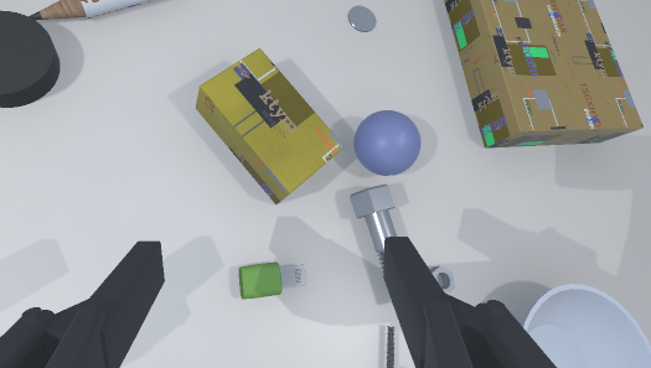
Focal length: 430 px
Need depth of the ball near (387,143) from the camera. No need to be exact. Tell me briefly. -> Measured from the camera, the ball near (387,143) is 26 centimeters away.
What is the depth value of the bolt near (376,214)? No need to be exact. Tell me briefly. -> Relative to the camera, the bolt near (376,214) sits at a depth of 27 centimeters.
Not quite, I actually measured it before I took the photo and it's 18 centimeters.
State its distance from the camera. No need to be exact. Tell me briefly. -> The distance between the lens and the bolt near (376,214) is 18 centimeters.
